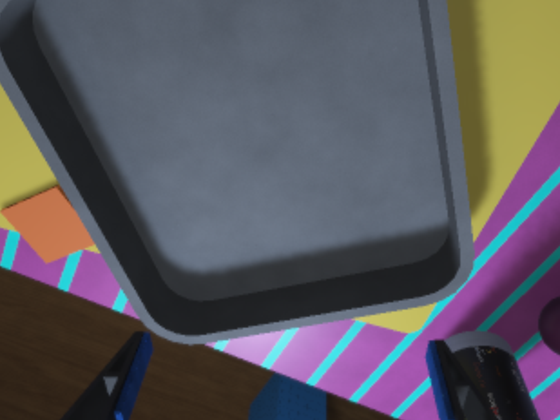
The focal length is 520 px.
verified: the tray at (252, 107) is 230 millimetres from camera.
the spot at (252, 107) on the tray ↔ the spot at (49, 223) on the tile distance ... 124 millimetres
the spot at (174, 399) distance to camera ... 1497 millimetres
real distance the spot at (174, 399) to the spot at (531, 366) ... 1354 millimetres
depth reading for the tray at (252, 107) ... 230 millimetres
